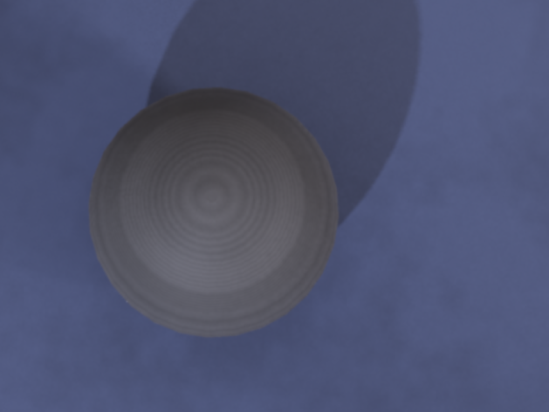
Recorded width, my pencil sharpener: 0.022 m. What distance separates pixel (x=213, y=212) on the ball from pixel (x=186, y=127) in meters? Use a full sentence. In the real scene, pixel (x=213, y=212) on the ball and pixel (x=186, y=127) are separated by 0.02 m, point to point.
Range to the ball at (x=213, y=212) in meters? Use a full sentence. The ball at (x=213, y=212) has a depth from the camera of 0.467 m.
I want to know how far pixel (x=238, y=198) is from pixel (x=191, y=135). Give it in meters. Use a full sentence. Measured in 3D, the distance from pixel (x=238, y=198) to pixel (x=191, y=135) is 0.017 m.
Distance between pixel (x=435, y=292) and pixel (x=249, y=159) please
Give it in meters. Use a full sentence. Taking depth into account, pixel (x=435, y=292) and pixel (x=249, y=159) are 0.071 m apart.
